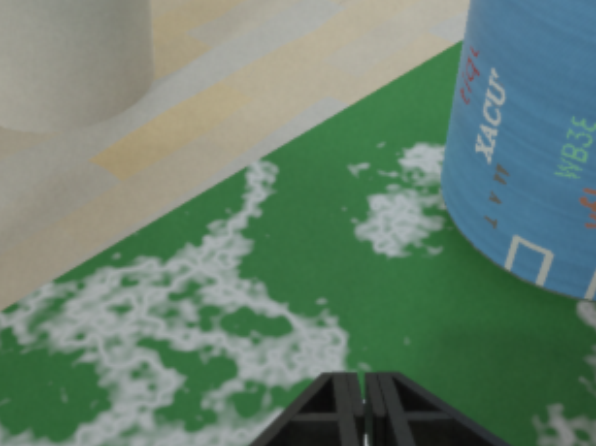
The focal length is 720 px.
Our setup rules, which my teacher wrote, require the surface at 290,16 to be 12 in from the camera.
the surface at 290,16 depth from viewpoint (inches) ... 10.1
